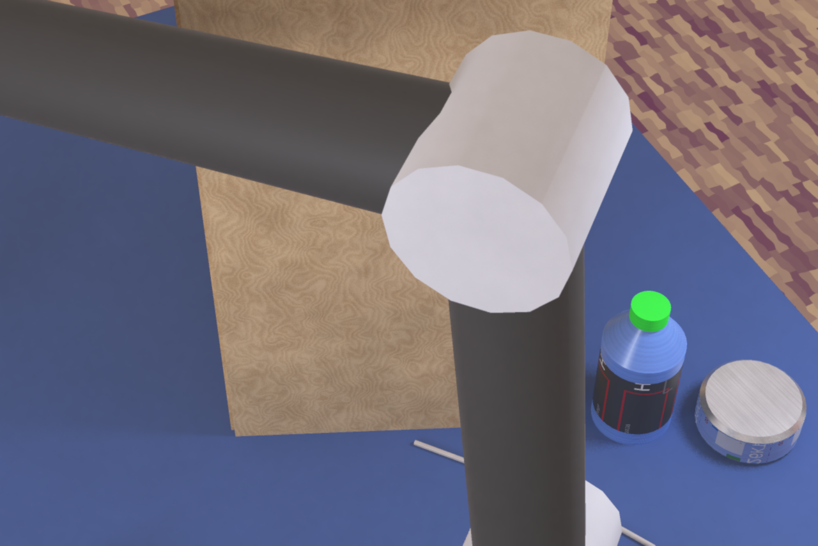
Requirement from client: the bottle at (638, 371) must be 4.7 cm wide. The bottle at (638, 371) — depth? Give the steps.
Physical size ≈ 6.4 cm
Edges: (598, 361), (680, 374)
Apparent size = √((680 − 598)² + (374 − 361)²) = 83 px
Focal length ≈ 1530 px
Distance = focal length × physical size ÷ apparent size = 1530 × 6.4 ÷ 83 = 118.0 cm
